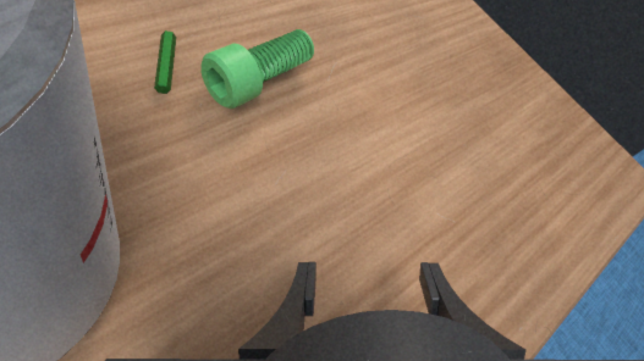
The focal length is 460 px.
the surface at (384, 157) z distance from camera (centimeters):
21.4
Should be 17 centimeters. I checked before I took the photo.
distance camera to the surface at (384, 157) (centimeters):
17
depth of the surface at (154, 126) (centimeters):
14.9
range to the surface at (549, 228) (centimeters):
17.6
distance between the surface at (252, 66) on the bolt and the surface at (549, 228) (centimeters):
12.8
